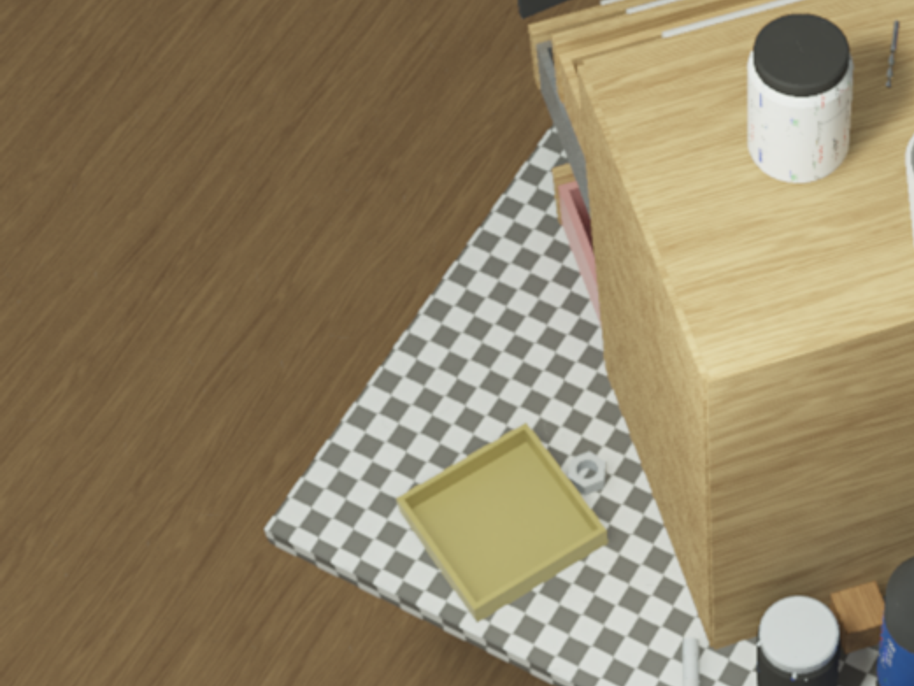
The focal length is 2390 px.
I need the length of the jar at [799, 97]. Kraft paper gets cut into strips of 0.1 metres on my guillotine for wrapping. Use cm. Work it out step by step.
Depth ≈ 176.3 cm
Endpoints: (799, 13), (799, 181)
Size in the image = 181 − 13 = 168 px
Actual size = depth × size in the image ÷ focal length = 176.3 × 168 ÷ 2390 = 12.4 cm
